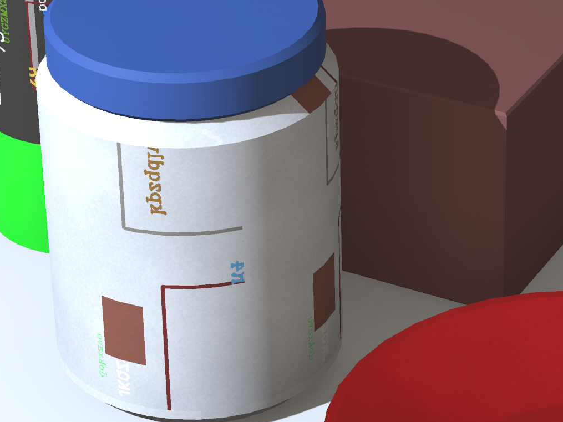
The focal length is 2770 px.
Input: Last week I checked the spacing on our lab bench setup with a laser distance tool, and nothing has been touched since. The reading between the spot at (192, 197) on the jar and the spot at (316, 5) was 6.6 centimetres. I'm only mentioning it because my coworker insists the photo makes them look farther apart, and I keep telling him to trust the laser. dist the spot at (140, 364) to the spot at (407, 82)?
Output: 12 centimetres
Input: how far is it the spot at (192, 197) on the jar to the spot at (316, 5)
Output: 6.6 centimetres
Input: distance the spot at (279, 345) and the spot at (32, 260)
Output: 12.2 centimetres
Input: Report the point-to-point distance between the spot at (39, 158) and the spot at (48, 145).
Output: 9.1 centimetres
